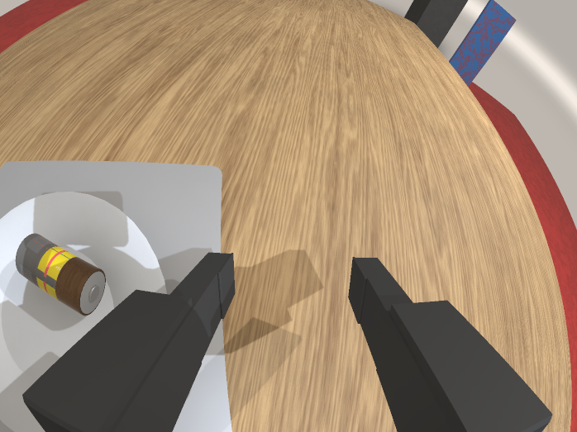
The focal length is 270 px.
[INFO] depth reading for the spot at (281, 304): 15cm
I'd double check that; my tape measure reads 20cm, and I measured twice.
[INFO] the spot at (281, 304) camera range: 20cm
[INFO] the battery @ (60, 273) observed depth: 12cm
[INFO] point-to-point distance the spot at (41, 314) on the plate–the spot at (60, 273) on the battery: 6cm
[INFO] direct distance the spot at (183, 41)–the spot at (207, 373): 47cm
